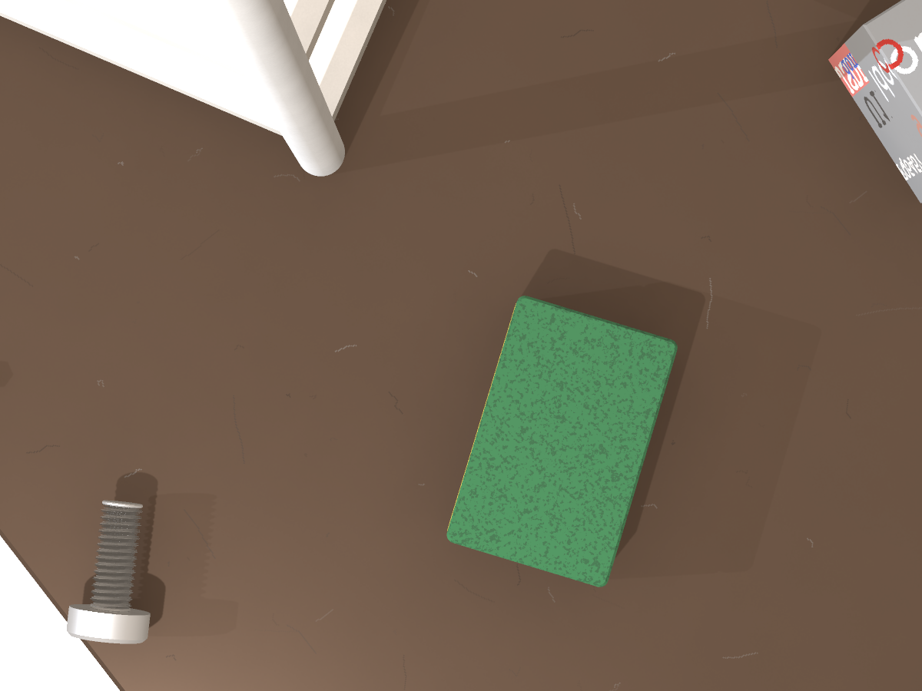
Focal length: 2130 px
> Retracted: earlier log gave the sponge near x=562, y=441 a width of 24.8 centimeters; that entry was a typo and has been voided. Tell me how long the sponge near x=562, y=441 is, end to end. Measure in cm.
approx. 9.5 centimetres
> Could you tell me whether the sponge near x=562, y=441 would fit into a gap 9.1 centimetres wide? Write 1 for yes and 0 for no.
1
